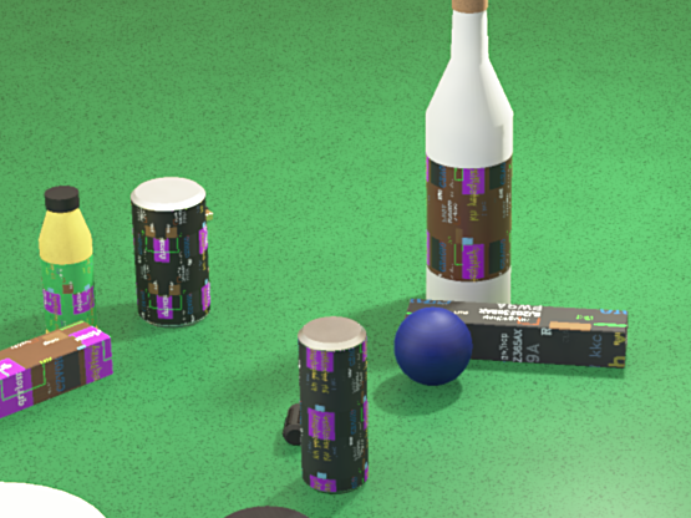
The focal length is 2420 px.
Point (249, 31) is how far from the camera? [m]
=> Approximately 2.85 meters.
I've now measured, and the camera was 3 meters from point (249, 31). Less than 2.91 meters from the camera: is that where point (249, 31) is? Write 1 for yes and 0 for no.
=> 0
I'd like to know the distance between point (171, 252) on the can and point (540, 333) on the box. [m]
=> Approximately 0.35 meters.
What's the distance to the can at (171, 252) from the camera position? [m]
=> Approximately 2.24 meters.
